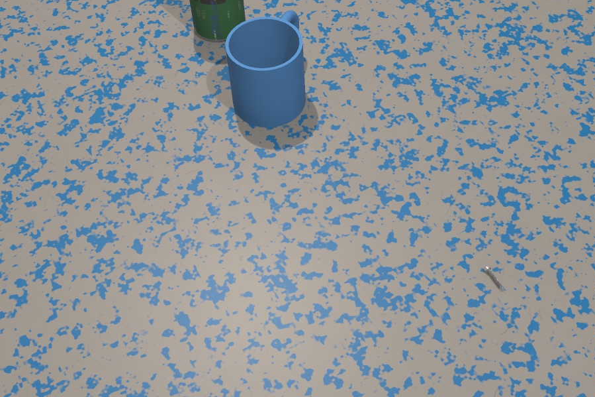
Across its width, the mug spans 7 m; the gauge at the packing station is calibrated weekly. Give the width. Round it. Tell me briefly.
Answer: It looks closer to 7cm, so I'd double-check that 7 m.
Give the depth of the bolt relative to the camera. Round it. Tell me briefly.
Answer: The bolt sits about 78cm away.
